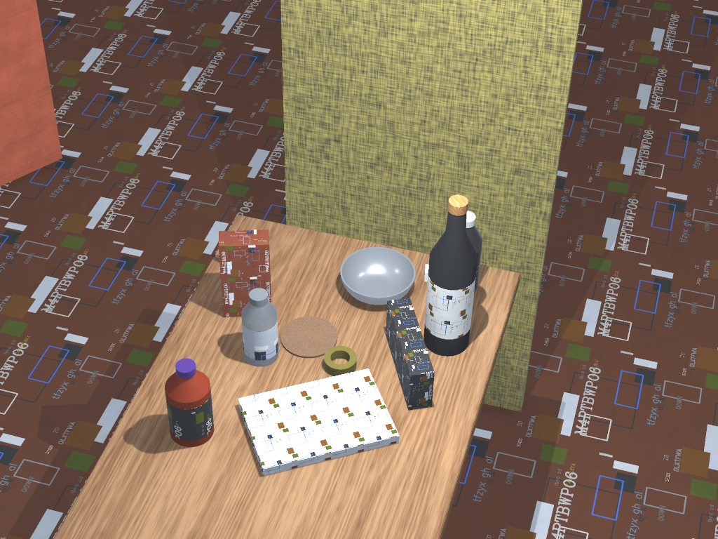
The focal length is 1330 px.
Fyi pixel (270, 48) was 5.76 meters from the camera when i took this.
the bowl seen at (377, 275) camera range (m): 3.28
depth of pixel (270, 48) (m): 5.76
